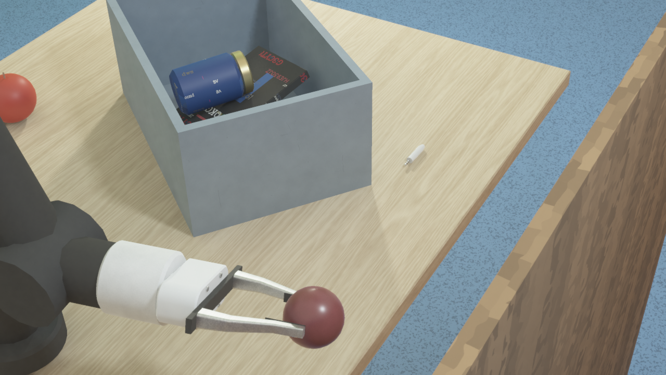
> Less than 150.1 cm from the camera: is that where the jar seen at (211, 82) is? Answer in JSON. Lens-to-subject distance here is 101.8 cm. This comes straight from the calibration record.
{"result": true}
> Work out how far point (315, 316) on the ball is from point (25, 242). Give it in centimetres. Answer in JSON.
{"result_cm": 22.1}
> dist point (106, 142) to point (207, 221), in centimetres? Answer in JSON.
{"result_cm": 21.1}
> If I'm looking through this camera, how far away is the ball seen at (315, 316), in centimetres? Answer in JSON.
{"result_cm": 65.8}
